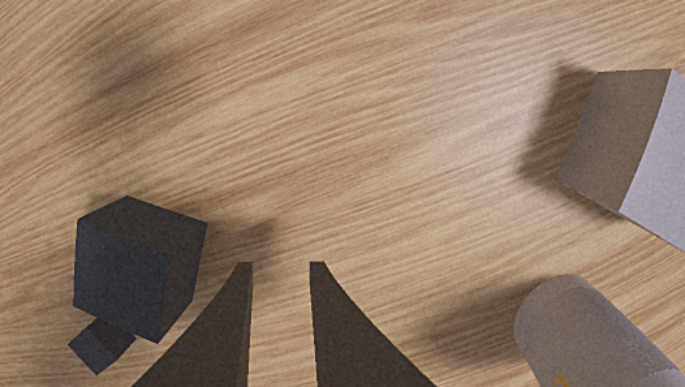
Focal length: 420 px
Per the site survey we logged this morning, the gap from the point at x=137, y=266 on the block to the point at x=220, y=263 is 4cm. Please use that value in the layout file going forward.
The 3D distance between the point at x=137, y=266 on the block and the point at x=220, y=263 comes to 4cm.
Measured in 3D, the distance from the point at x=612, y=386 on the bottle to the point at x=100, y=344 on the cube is 18cm.
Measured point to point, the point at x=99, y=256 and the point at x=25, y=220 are 8cm apart.
